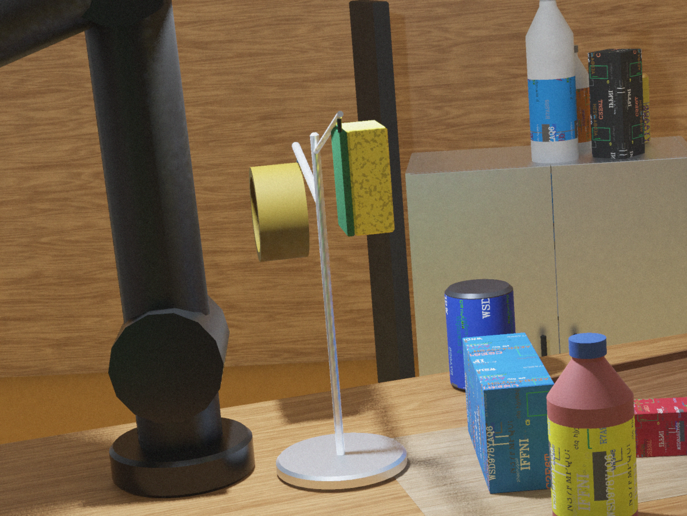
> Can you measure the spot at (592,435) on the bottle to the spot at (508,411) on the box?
0.13 m
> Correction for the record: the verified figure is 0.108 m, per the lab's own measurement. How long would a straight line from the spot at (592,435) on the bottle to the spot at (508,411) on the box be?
0.108 m
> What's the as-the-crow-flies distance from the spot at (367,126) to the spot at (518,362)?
0.248 m
